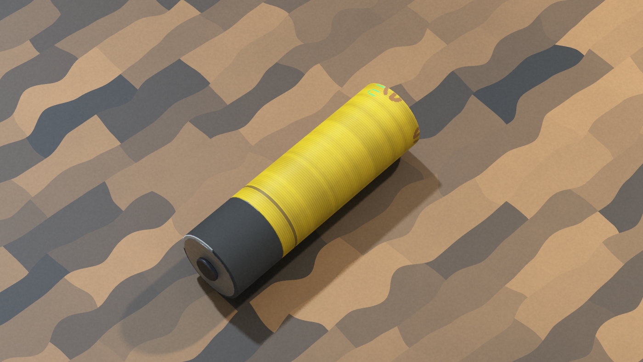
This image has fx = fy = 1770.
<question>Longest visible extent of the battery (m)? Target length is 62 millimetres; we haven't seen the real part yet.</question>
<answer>Approximately 0.073 m.</answer>
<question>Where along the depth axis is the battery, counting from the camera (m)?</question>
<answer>Estimated at 0.463 m.</answer>
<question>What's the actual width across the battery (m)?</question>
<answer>I'd put it at 0.021 m.</answer>
